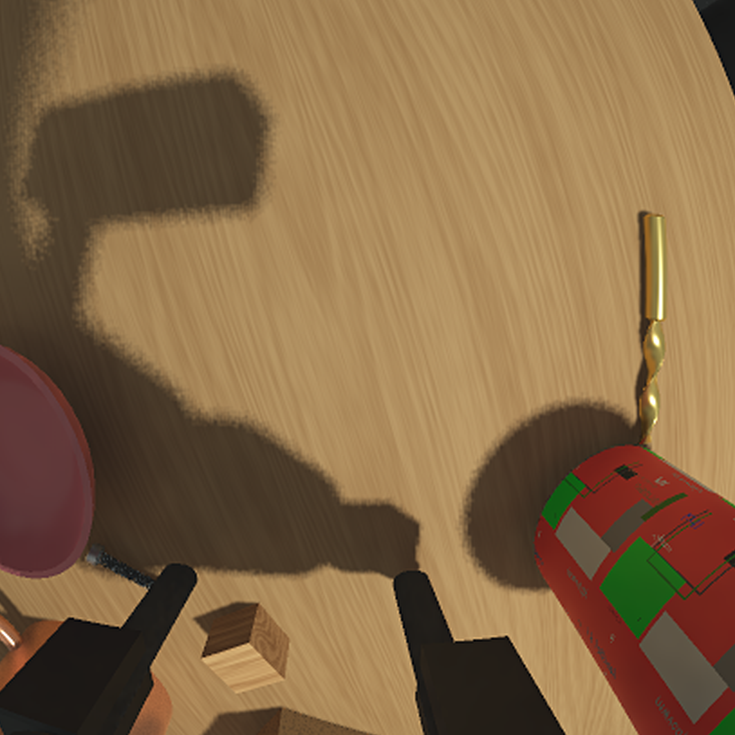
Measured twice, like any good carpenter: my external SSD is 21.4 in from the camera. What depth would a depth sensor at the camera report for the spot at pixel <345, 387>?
roughly 5.7 in
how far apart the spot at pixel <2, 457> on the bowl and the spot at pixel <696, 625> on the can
roughly 9.1 in
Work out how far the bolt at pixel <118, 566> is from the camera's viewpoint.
roughly 5.8 in
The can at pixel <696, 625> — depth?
roughly 2.8 in
